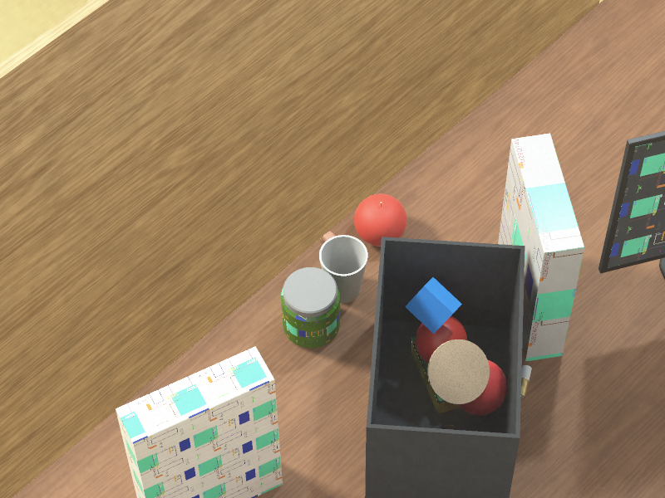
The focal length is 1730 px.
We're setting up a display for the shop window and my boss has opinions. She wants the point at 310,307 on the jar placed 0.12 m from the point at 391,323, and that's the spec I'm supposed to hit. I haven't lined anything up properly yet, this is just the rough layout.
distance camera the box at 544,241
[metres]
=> Approx. 2.32 m.
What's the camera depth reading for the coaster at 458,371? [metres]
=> Approx. 2.39 m.
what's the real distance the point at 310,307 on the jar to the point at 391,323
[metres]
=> Approx. 0.16 m.
